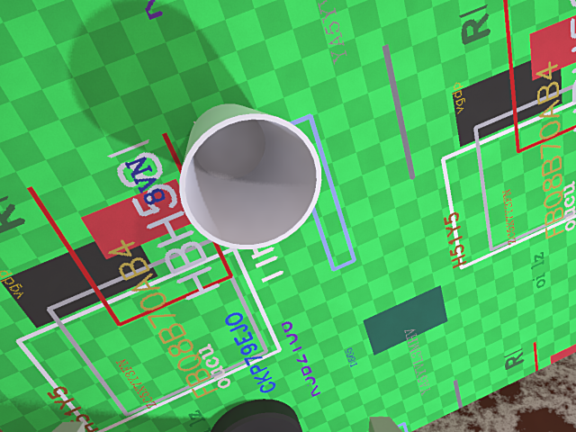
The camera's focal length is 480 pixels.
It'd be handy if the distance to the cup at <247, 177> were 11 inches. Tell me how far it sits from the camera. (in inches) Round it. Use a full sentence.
The distance from the camera to the cup at <247, 177> is 14 inches.
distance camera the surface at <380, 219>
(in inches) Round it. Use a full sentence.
The scene depth at the surface at <380, 219> is 16 inches.
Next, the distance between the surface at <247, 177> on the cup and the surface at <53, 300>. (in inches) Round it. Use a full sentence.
The vector from the surface at <247, 177> on the cup to the surface at <53, 300> has a length of 7 inches.
